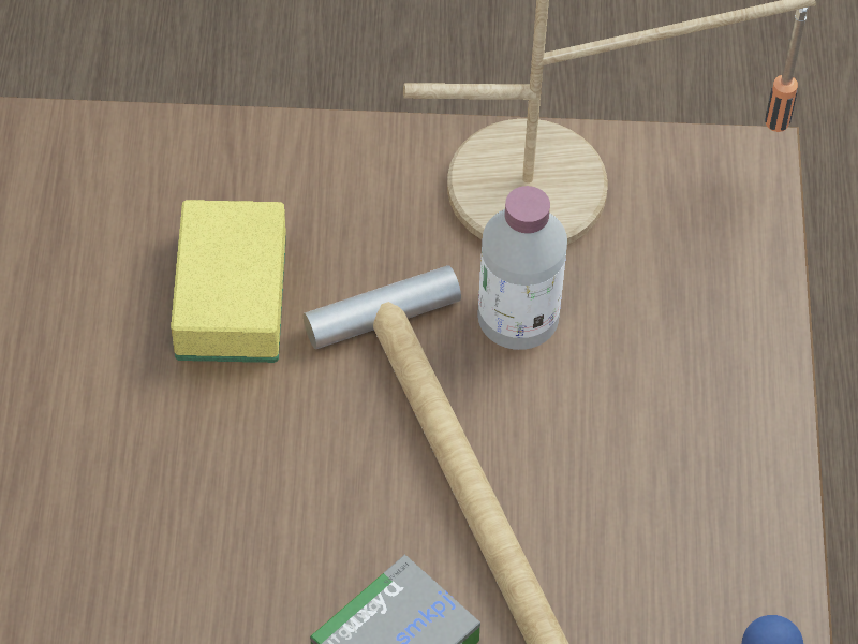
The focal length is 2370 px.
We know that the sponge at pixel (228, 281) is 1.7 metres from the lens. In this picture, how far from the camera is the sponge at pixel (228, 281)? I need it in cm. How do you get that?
Distance from the camera ≈ 170.0 cm (given)
Answer: 170.0 cm
